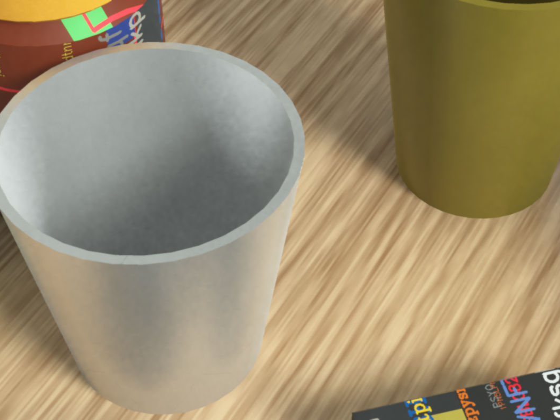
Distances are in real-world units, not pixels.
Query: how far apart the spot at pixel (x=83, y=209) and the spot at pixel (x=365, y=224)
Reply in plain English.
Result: roughly 10.4cm
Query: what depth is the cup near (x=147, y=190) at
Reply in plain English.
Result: Depth: 40.5cm.
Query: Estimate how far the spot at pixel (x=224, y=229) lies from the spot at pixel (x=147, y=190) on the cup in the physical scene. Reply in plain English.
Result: 2.8cm or so.
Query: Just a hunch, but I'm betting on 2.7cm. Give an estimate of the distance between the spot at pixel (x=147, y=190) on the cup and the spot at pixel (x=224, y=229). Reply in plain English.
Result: About 2.8cm, straight-line.
